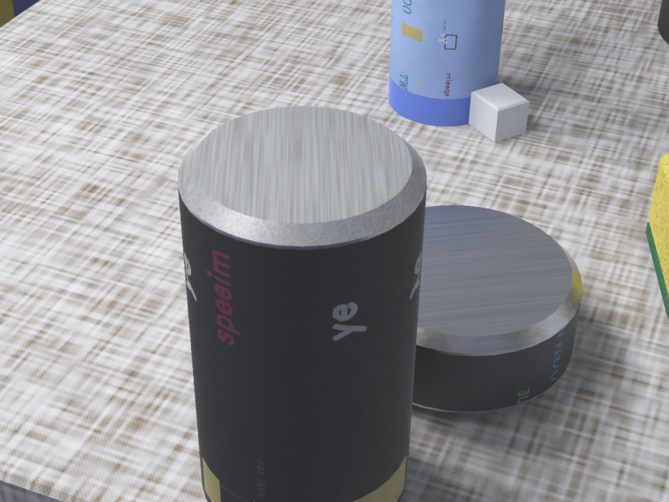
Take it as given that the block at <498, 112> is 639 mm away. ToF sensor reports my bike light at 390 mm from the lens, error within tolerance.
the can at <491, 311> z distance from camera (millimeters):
469
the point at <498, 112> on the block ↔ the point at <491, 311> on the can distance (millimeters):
198
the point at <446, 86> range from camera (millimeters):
650
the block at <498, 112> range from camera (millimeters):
639
